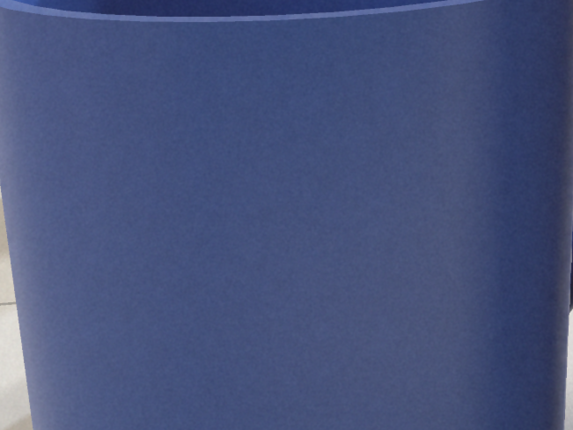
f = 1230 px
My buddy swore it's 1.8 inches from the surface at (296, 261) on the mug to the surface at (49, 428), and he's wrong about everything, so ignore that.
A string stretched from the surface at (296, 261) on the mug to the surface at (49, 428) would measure 1.9 inches.
